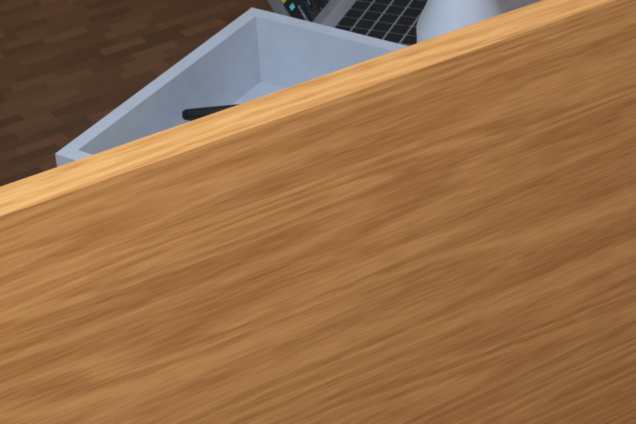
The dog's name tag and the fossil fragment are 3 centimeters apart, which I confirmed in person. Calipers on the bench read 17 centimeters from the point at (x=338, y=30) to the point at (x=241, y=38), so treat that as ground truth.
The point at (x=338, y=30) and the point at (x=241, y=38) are 17 centimeters apart.
